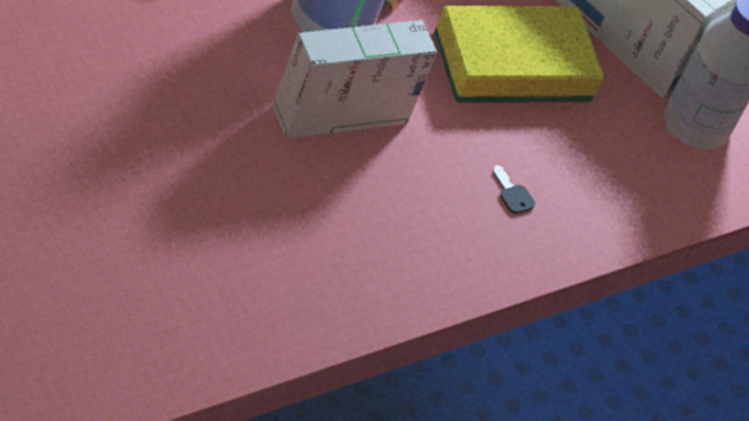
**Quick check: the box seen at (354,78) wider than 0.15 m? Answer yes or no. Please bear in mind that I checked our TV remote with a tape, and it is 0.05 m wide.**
no

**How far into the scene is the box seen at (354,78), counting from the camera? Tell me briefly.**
1.73 m from the camera.

